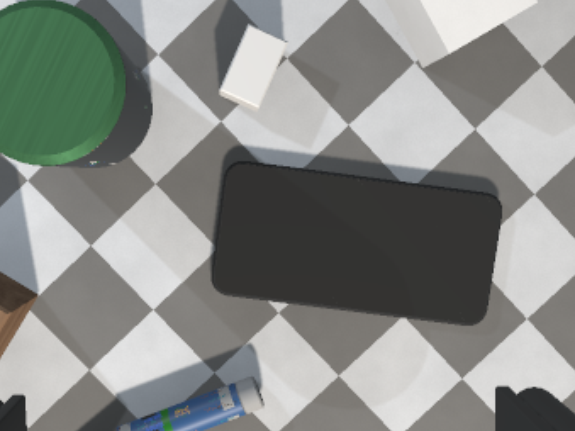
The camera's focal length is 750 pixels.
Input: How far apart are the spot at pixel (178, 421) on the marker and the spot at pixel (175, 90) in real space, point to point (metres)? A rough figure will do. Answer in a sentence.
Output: The 3D distance between the spot at pixel (178, 421) on the marker and the spot at pixel (175, 90) comes to 0.18 meters.
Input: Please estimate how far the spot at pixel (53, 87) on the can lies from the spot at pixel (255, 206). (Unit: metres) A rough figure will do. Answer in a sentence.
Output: Taking depth into account, the spot at pixel (53, 87) on the can and the spot at pixel (255, 206) are 0.15 meters apart.
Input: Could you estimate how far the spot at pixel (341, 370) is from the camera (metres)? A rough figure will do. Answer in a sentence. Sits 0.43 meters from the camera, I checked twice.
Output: The distance from the camera to the spot at pixel (341, 370) is 0.43 meters.
